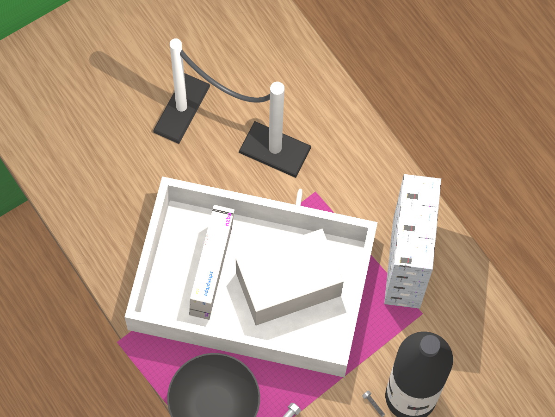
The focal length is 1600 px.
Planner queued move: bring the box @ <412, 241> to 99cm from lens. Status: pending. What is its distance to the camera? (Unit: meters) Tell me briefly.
The depth is 2.59m.
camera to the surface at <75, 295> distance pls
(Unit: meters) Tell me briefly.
3.54m or so.
